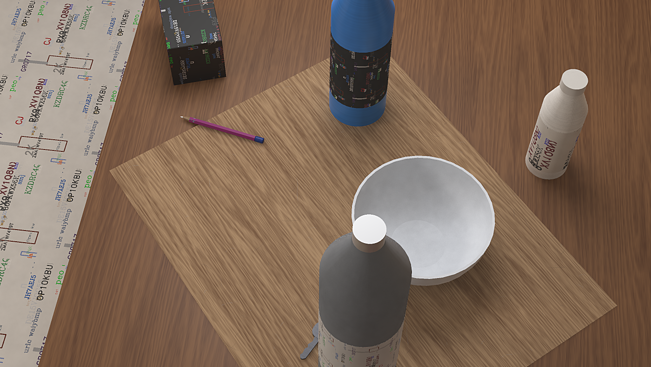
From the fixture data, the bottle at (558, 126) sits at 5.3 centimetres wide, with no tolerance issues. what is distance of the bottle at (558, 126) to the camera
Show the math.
Actual span ≈ 5.3 cm (your figure)
Endpoints: (538, 116), (580, 130)
Span in the image = √((580 - 538)² + (130 - 116)²) = 44 px
Focal length ≈ 1010 px
Distance from the camera = focal length × actual span / span in the image = 1010 × 5.3 / 44 = 121.7 cm
